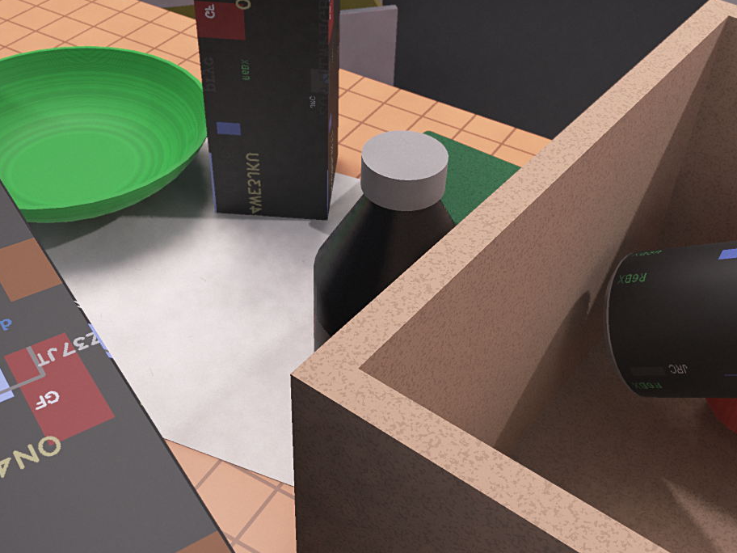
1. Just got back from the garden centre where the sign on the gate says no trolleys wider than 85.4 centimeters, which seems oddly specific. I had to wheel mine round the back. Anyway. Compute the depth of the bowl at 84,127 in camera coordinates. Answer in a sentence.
The bowl at 84,127 sits about 62.2 centimeters away.
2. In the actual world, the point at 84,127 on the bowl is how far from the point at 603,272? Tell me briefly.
Close to 37.2 centimeters.
